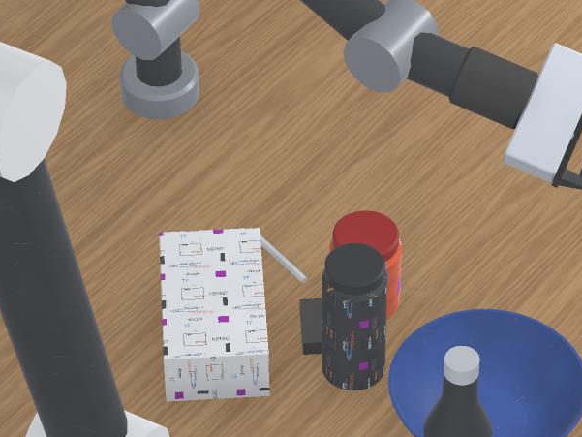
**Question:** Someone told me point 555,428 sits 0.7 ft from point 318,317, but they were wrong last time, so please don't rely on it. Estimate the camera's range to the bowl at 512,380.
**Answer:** 8.3 ft

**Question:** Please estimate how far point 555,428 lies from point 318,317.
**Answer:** 0.9 ft

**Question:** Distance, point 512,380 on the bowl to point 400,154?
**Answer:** 1.1 ft

